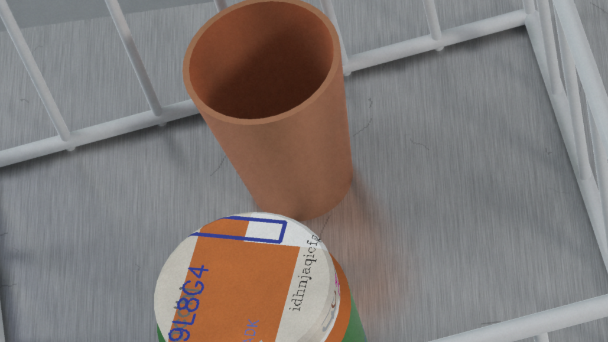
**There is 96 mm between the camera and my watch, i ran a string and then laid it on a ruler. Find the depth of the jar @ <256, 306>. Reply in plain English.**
The distance from the camera to the jar @ <256, 306> is 852 mm.

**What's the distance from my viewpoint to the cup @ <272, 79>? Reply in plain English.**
In camera coordinates, the cup @ <272, 79> has a depth of 991 mm.

